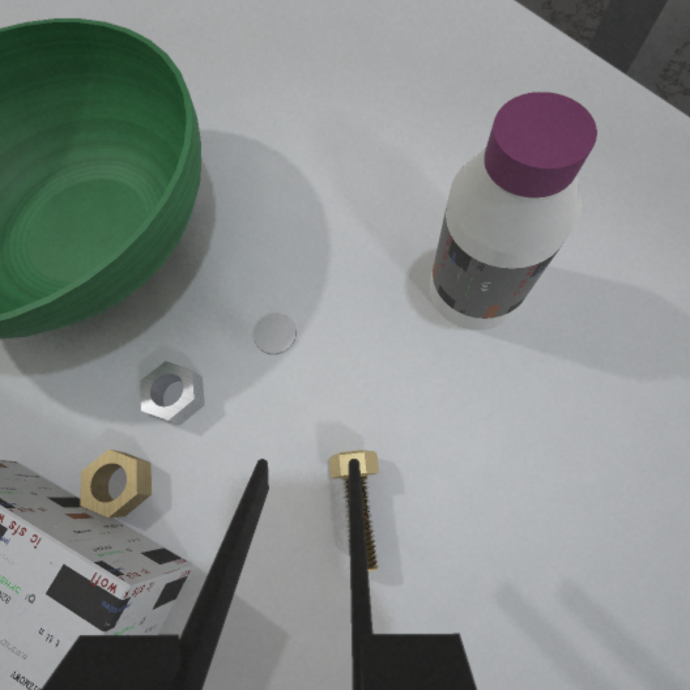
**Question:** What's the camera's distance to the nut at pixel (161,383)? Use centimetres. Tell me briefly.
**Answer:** The camera sees the nut at pixel (161,383) at a depth of 21.7cm.

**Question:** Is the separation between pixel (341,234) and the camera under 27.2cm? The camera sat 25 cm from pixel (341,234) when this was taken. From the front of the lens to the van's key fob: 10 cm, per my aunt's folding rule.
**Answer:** Yep

